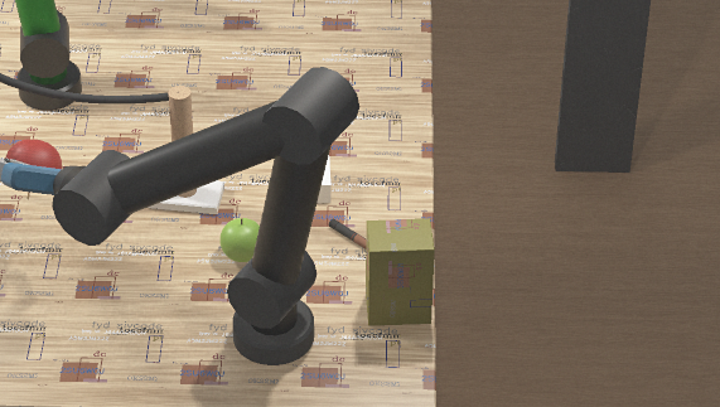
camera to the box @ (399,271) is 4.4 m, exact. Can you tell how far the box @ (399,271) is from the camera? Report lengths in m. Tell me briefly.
The box @ (399,271) has a depth from the camera of 4.4 m.

